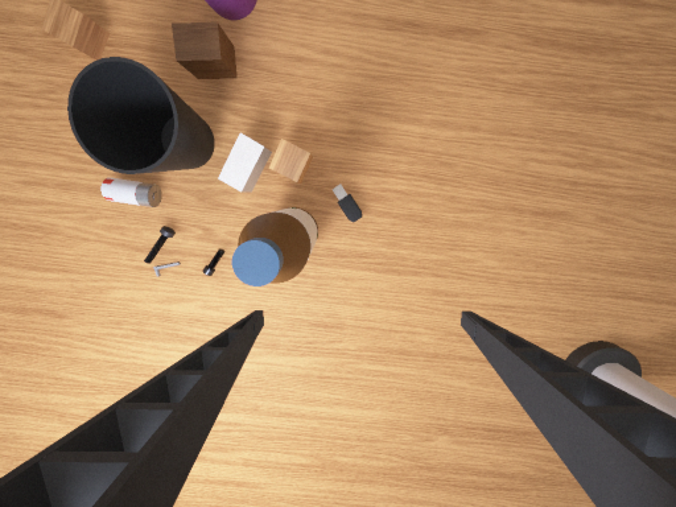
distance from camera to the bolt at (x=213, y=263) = 0.34 metres
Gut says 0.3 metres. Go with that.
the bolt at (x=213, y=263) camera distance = 0.34 metres
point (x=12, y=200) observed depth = 0.33 metres
